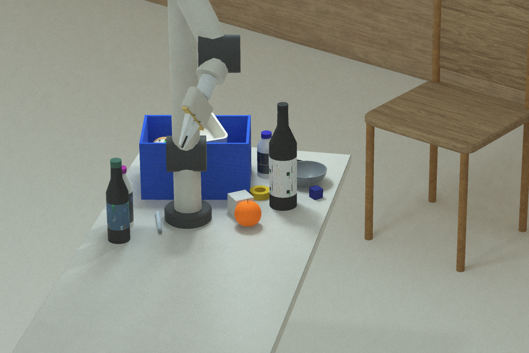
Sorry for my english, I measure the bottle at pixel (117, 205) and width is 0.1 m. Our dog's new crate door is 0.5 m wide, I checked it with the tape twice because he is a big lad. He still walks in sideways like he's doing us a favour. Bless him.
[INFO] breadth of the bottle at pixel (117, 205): 0.1 m
